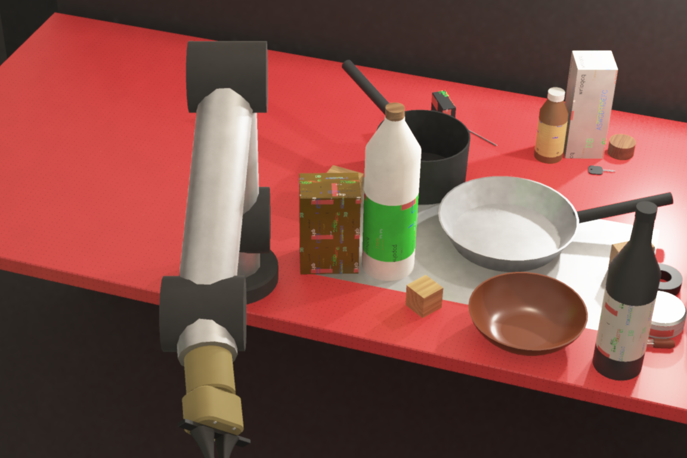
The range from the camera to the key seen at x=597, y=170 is 2.5 metres.
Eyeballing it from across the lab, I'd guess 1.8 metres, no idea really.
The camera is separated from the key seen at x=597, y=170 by 2.5 metres.
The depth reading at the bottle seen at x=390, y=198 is 2.1 metres.
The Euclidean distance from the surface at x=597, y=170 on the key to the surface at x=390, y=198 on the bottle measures 0.5 metres.
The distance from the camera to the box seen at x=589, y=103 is 2.5 metres.
